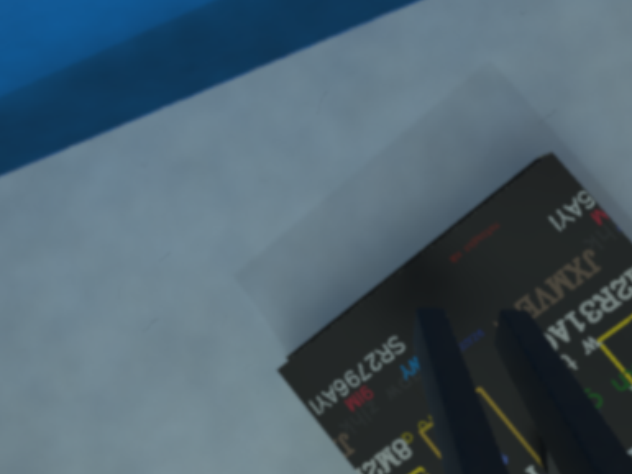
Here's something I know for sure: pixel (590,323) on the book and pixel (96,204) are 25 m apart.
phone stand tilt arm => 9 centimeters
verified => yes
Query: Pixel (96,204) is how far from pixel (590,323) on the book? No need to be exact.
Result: About 25 centimeters, going by the photo. Is 25 m a typo?
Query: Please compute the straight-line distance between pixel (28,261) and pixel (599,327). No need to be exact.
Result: about 29 centimeters
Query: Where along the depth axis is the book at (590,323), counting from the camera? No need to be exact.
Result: about 19 centimeters
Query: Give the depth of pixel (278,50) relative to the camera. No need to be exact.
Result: about 35 centimeters
